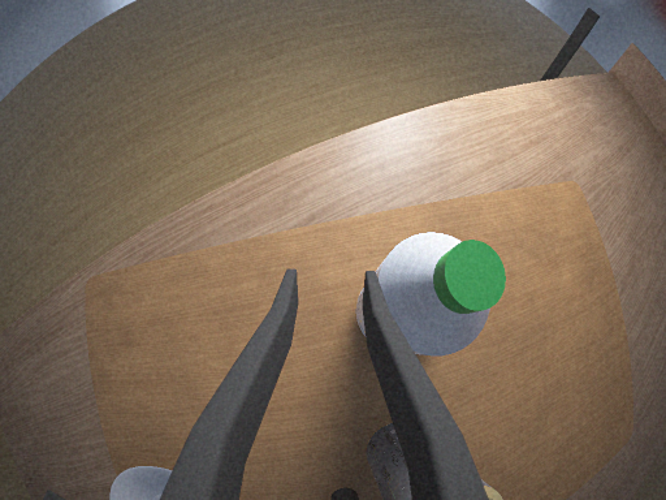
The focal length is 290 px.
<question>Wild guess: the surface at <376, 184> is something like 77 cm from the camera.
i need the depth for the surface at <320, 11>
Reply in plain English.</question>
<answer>The z-distance from the camera to the surface at <320, 11> is 166.6 cm.</answer>
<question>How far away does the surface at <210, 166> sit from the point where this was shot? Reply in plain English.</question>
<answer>The range from the camera to the surface at <210, 166> is 118.7 cm.</answer>
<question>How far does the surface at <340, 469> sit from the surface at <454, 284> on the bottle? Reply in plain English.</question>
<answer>A straight line from the surface at <454, 284> on the bottle to the surface at <340, 469> would be 20.1 cm long.</answer>
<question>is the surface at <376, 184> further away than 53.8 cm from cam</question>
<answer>no</answer>
